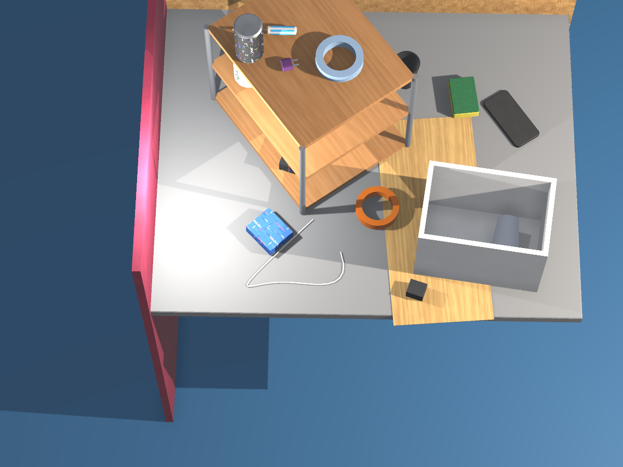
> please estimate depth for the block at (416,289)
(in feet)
~14.5 ft
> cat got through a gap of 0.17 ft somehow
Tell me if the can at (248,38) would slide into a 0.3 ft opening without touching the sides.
yes
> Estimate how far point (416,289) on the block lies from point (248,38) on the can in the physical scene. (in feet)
~2.4 ft
